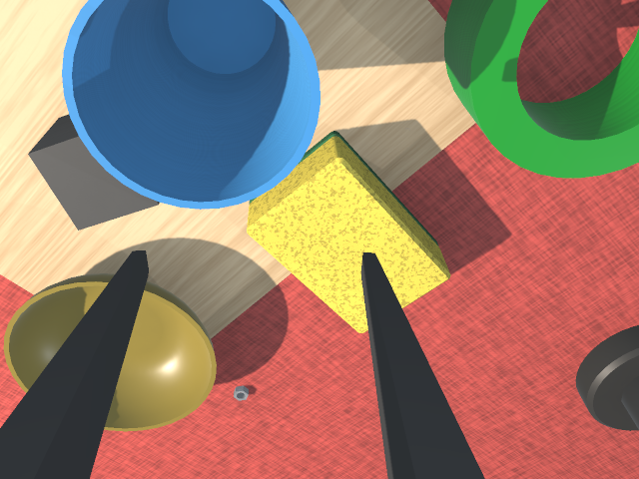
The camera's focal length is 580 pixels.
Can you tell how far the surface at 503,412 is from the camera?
444 mm
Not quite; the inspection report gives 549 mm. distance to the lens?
549 mm
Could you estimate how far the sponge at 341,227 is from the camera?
370 mm
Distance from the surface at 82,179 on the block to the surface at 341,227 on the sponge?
160 mm
